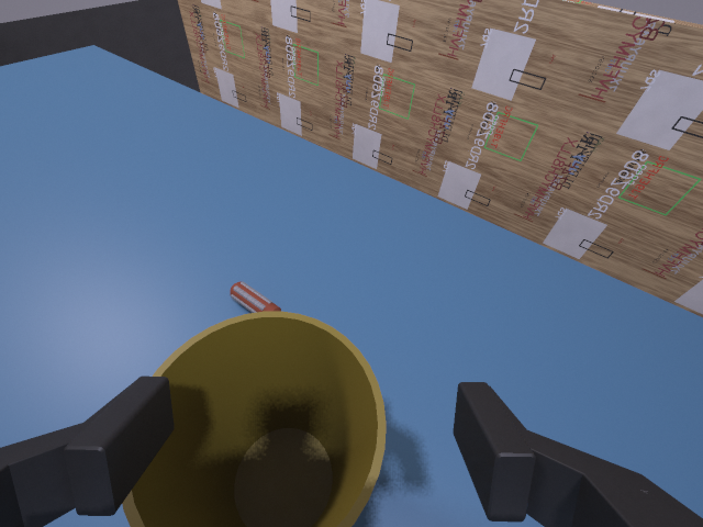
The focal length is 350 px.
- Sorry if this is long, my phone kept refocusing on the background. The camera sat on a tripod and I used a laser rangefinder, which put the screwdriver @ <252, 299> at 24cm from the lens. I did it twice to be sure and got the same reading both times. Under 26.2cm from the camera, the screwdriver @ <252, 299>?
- Yes
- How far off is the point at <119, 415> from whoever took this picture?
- Approx. 7.9cm
